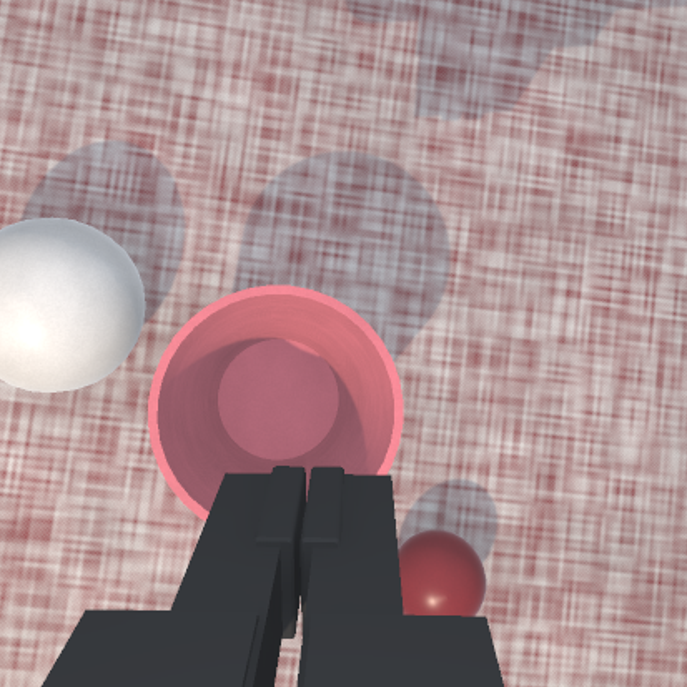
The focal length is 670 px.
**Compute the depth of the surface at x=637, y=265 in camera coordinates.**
12 inches

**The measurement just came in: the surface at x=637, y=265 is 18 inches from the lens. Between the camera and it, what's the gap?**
18 inches

